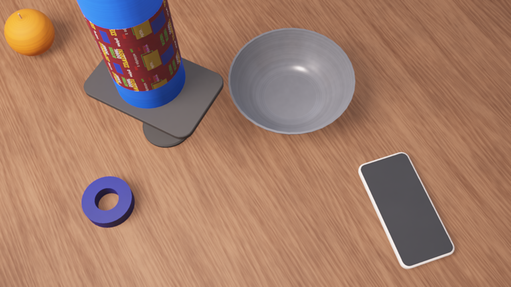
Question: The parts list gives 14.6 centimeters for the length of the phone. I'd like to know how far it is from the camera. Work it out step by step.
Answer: Real span = 14.6 cm (from the question)
Opposite edges: (382, 157), (430, 261)
Span in pixels = sqrt((430 - 382)^2 + (261 - 157)^2) = 115 px
Focal length ≈ 570 px
Distance from the camera = focal length * real span / span in pixels = 570 * 14.6 / 115 = 72.4 cm
